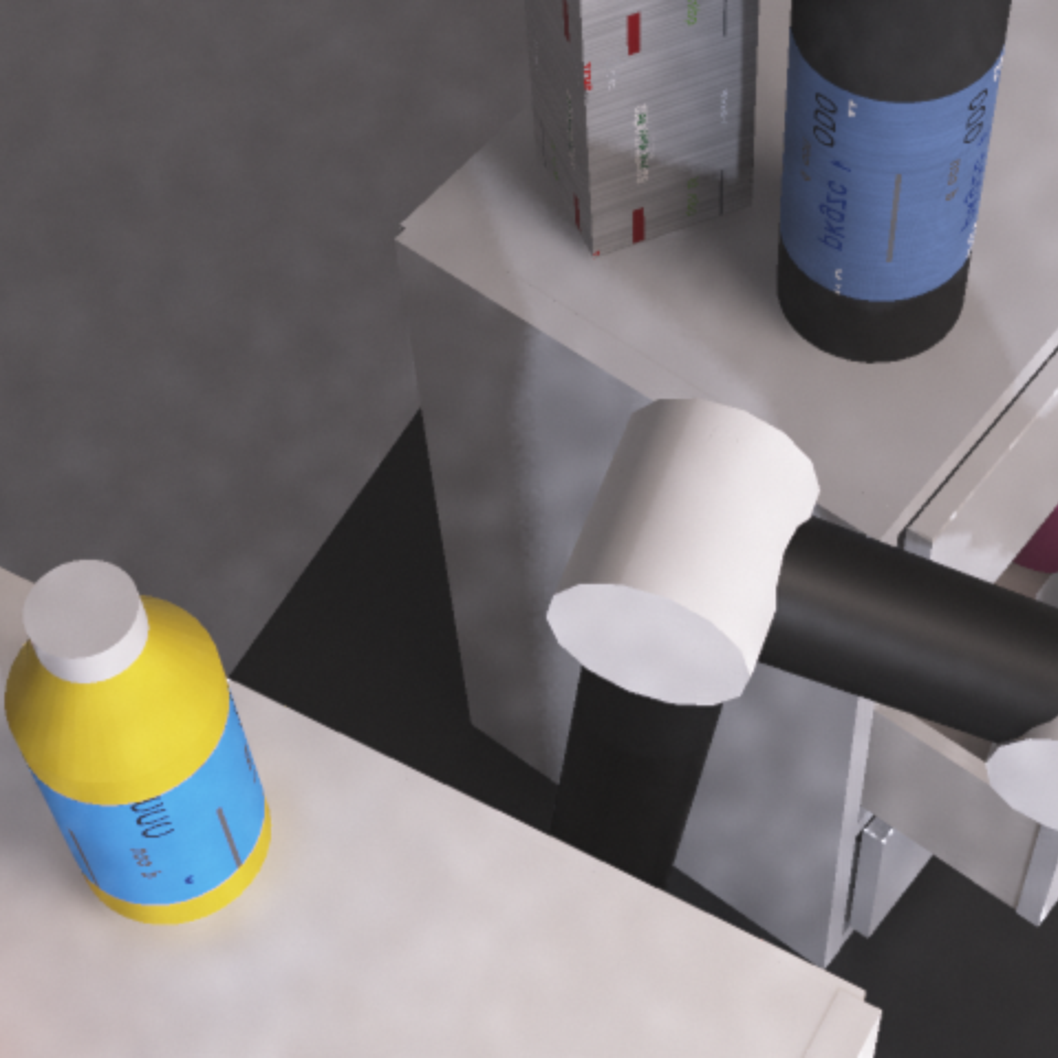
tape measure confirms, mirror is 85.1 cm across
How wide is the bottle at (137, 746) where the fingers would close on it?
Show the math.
Depth: about 66.3 cm
Opposite edges: (39, 788), (231, 692)
Size in the image = sqrt((231 - 39)^2 + (788 - 692)^2) = 215 px
Focal length: about 2420 px
Actual size = depth * size in the image / focal length = 66.3 * 215 / 2420 = 5.9 cm
